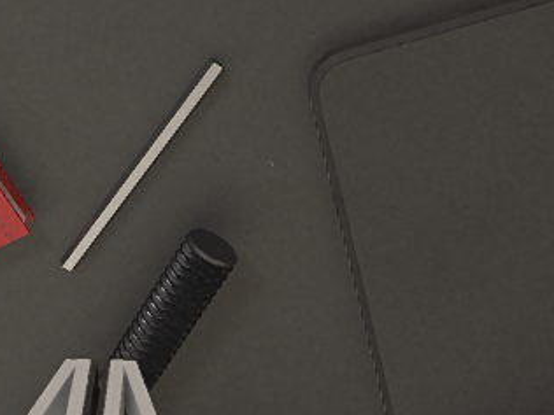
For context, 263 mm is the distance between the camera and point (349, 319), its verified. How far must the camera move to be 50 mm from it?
213 mm
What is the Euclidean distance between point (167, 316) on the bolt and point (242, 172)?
about 48 mm
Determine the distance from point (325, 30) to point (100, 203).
about 83 mm
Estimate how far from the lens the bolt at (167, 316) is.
about 230 mm
